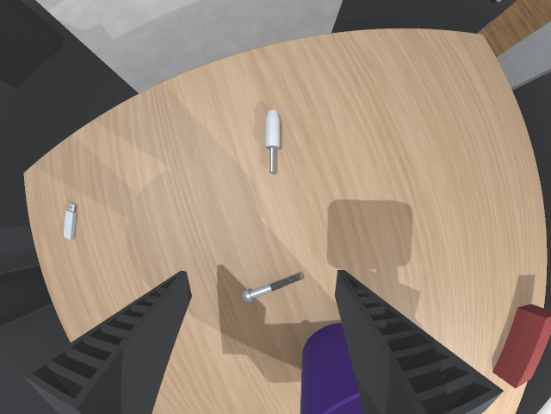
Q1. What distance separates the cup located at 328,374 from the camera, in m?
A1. 0.104 m

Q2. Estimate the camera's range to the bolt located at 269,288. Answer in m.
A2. 0.159 m

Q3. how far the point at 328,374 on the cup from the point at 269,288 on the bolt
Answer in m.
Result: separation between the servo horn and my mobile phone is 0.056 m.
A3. 0.072 m

